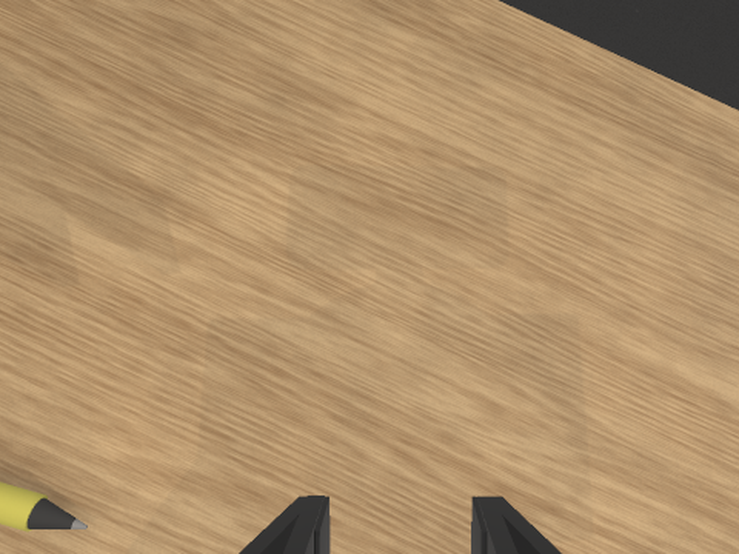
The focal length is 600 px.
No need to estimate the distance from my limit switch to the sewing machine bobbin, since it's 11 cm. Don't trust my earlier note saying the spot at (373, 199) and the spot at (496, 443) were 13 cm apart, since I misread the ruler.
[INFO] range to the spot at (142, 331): 19 cm
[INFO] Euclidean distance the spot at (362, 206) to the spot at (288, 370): 6 cm
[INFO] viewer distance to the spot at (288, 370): 19 cm
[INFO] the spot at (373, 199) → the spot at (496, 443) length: 9 cm
